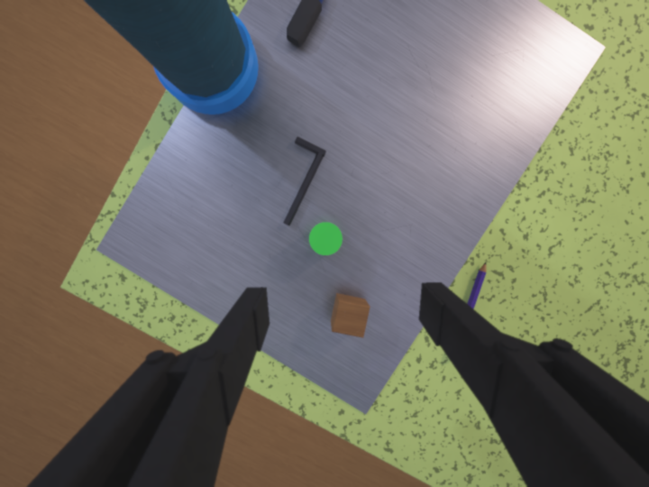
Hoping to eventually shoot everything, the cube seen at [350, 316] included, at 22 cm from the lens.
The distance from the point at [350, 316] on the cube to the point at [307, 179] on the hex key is 13 cm.
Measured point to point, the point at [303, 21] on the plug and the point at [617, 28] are 31 cm apart.
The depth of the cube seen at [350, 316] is 23 cm.
